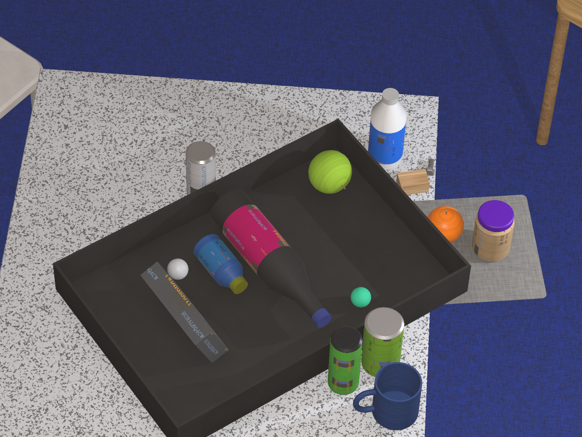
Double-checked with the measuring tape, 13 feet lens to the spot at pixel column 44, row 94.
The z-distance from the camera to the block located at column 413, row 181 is 12.5 feet.
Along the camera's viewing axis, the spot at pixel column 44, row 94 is 13 feet out.
